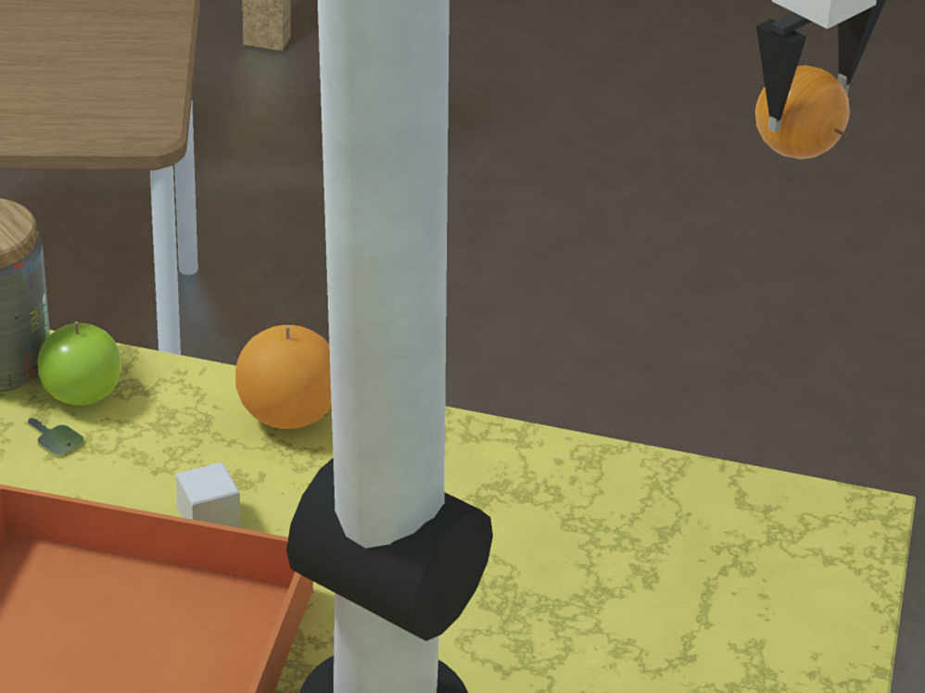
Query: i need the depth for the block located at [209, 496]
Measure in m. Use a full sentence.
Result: The camera sees the block located at [209, 496] at a depth of 1.51 meters.
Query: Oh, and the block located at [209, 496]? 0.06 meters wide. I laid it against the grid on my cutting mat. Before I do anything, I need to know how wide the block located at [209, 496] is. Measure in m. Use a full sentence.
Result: Width-wise, the block located at [209, 496] comes in at 0.06 meters.
